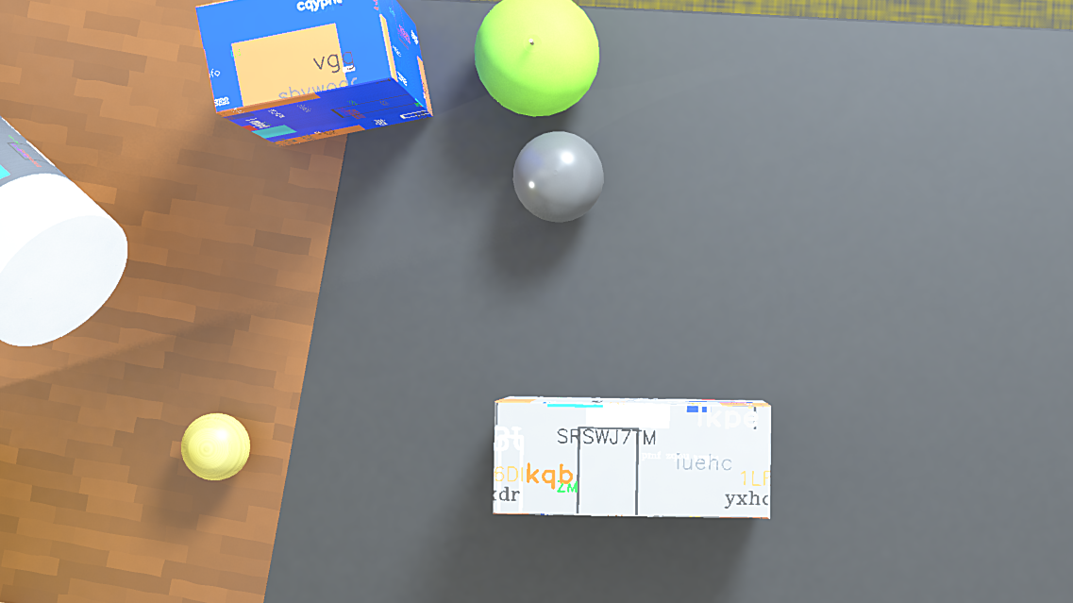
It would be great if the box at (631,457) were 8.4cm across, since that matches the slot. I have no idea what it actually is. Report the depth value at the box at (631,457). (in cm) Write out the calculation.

True size: about 7.0 cm
Opposite edges: (631, 516), (633, 399)
Size in the image = sqrt((633 - 631)^2 + (516 - 399)^2) = 117 px
Focal length: about 1710 px
Distance = focal length * true size / size in the image = 1710 * 7.0 / 117 = 102.3 cm
